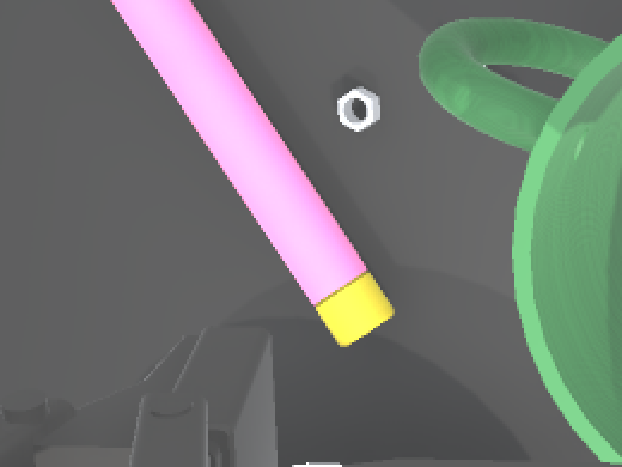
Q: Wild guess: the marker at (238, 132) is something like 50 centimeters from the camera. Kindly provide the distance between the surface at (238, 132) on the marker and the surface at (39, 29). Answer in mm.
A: 78
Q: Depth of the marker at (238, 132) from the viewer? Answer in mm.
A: 323
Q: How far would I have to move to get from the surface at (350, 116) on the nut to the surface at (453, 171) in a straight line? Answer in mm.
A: 31
